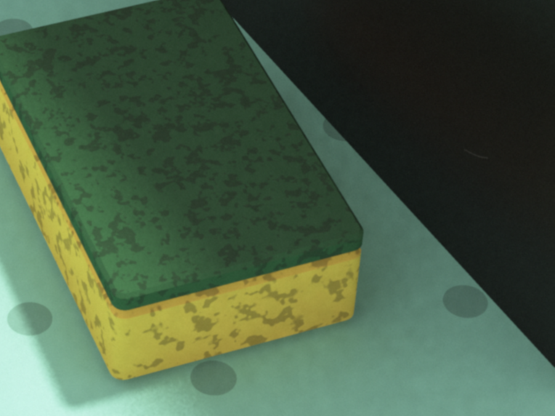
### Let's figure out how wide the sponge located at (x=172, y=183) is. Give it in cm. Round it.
7 centimetres

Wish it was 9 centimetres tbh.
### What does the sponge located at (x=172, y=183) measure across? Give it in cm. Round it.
7 centimetres

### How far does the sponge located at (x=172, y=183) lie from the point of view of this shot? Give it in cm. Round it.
61 centimetres

